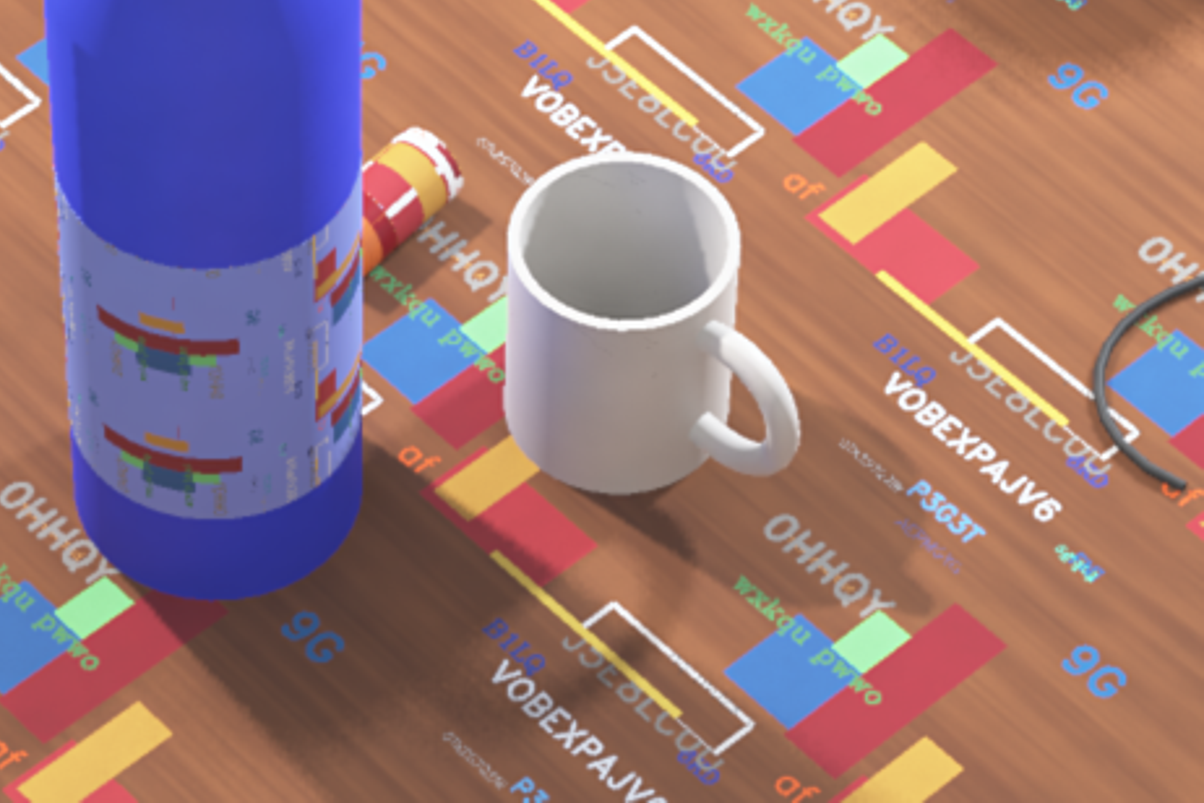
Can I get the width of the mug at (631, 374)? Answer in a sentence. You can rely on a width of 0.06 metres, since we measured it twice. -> It's 0.06 metres.
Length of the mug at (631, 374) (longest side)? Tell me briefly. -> 0.09 metres.
